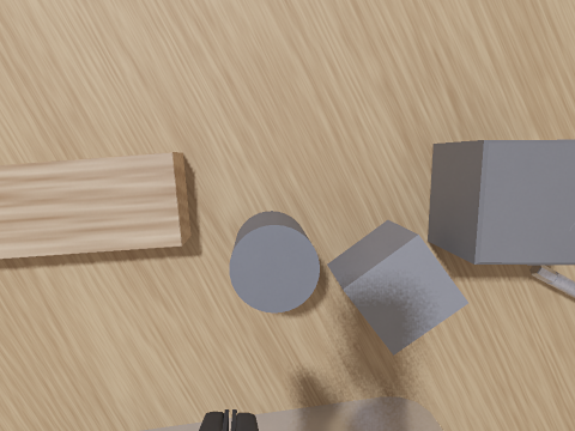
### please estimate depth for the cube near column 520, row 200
About 18 cm

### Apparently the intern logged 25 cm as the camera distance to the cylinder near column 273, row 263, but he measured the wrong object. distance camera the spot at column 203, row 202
About 22 cm

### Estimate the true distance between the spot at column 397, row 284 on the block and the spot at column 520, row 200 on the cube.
About 6 cm

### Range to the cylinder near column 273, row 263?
About 18 cm

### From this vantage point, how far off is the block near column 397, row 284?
About 19 cm

